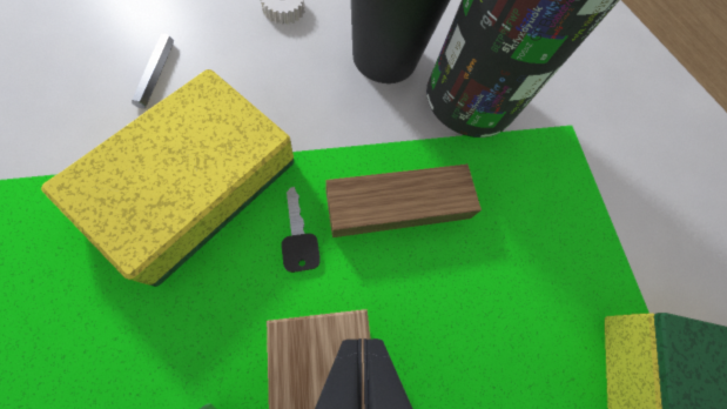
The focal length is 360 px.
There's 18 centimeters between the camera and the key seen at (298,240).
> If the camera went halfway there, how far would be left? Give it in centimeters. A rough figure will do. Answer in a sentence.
Going by the figure you gave, it's 9 centimeters.
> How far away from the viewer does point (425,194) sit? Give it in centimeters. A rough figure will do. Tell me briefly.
18 centimeters from the camera.
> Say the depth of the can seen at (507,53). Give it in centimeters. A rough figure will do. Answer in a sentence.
It's 15 centimeters away.
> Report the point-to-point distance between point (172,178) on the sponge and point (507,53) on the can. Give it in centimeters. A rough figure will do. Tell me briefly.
15 centimeters
